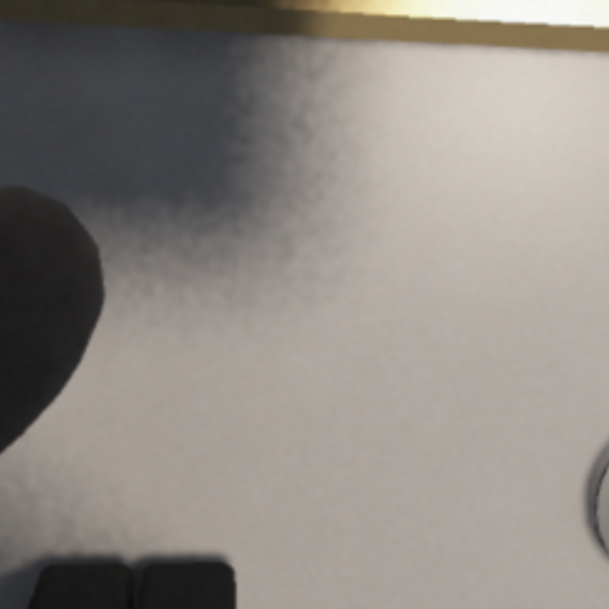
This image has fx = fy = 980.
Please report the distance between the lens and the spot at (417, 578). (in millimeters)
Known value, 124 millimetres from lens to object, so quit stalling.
Depth: 124 millimetres.

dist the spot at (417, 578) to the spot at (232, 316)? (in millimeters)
I get 40 millimetres.

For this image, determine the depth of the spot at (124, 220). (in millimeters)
The depth is 112 millimetres.

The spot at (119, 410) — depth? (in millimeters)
The camera is 118 millimetres from the spot at (119, 410).

